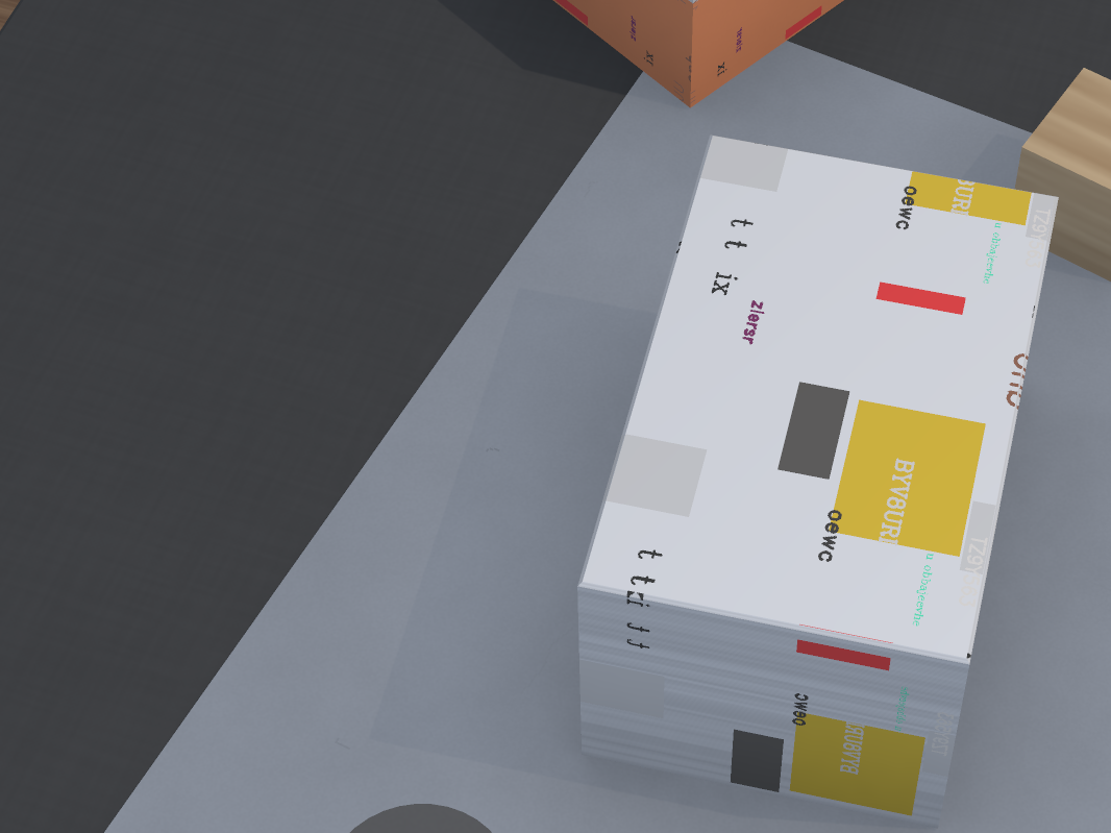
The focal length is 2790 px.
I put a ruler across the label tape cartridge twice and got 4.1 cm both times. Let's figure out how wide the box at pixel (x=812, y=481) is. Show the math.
Depth ≈ 55.6 cm
Edge pixels: (620, 440), (998, 512)
Size in pixels = √((998 − 620)² + (512 − 440)²) = 385 px
True size = depth × size in pixels ÷ focal length = 55.6 × 385 ÷ 2790 = 7.7 cm
